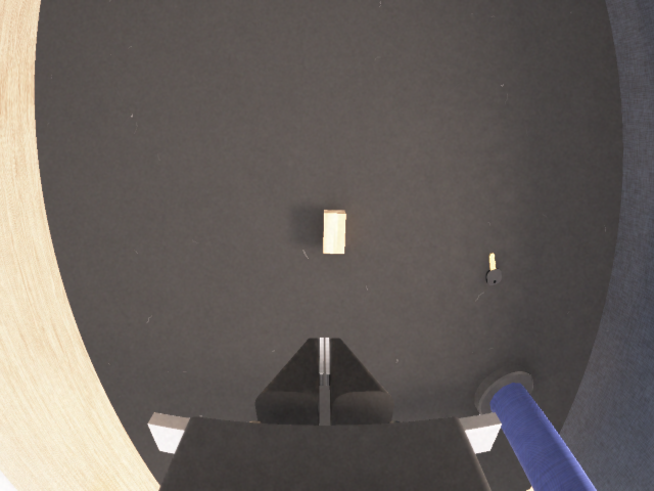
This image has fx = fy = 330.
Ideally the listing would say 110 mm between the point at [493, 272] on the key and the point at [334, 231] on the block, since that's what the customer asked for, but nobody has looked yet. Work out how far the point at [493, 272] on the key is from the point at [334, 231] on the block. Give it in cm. 18.9 centimeters
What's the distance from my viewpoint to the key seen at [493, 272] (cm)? 34.3 centimeters
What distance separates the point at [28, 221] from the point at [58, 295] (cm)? 41.3 centimeters
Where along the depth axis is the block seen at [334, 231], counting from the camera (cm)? 31.3 centimeters
